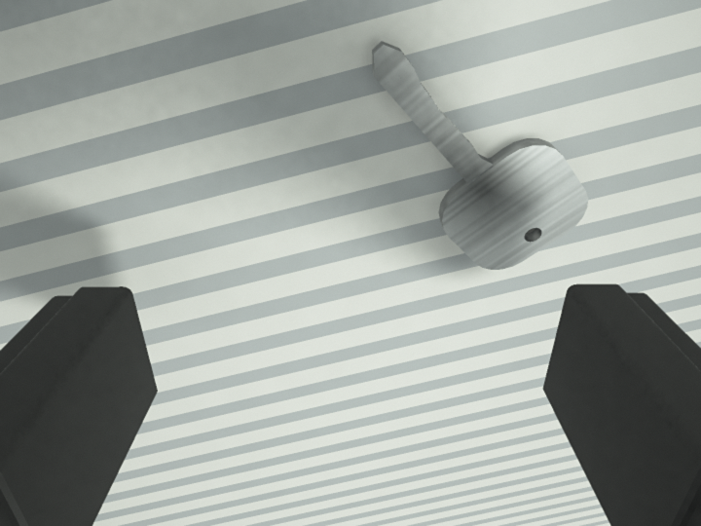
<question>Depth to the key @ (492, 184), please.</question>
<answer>The camera is 4 inches from the key @ (492, 184).</answer>
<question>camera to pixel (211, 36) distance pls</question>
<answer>3 inches from the camera.</answer>
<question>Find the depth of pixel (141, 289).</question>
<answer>Around 4 inches.</answer>
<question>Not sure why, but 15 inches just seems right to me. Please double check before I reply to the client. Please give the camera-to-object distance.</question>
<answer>Its depth is about 4 inches.</answer>
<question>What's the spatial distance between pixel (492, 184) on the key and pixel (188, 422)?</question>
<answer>I'd say 4 inches.</answer>
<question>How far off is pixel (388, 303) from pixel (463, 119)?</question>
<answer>About 2 inches, straight-line.</answer>
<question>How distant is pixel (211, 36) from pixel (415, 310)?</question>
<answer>Looks like 3 inches.</answer>
